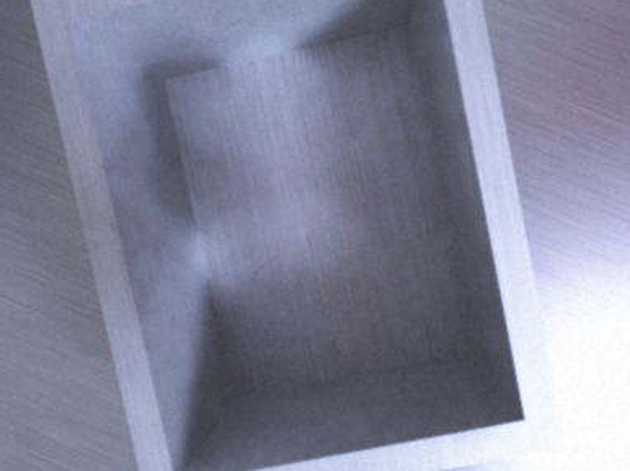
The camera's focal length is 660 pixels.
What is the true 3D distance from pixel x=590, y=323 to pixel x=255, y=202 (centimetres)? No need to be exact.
11
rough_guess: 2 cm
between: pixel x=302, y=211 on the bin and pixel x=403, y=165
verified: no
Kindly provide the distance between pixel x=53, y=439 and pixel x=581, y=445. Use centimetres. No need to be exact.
17
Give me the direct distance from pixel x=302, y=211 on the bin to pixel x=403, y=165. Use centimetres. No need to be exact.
3
